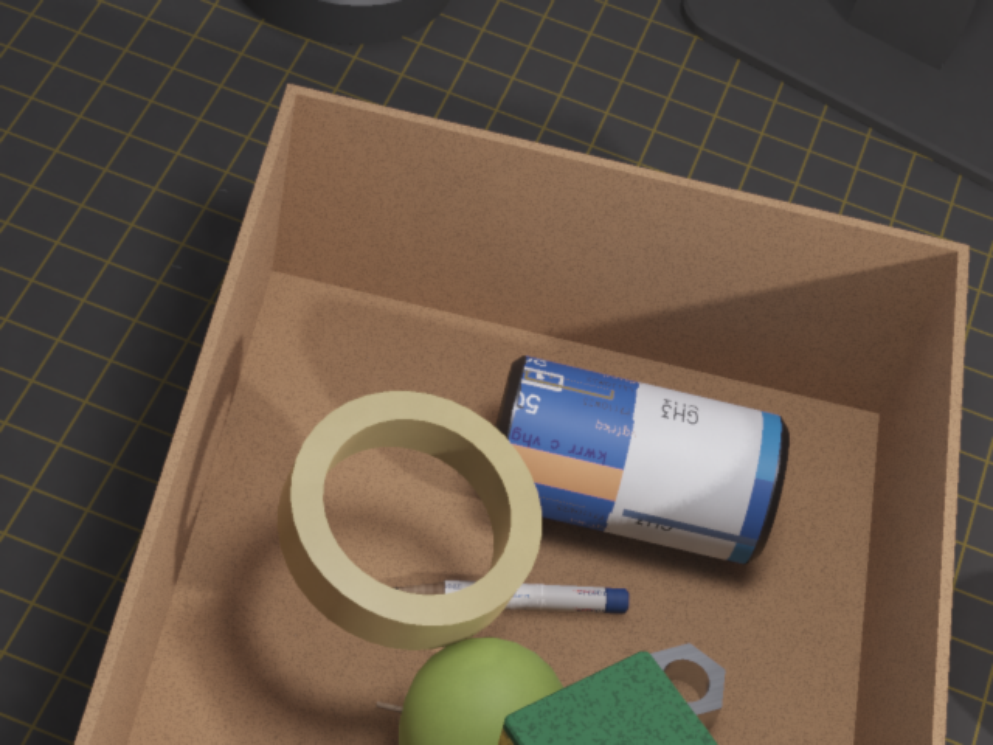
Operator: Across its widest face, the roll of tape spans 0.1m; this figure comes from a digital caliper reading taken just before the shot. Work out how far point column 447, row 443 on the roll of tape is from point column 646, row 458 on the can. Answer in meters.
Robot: ~0.09m
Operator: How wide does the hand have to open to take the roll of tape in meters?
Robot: 0.1m
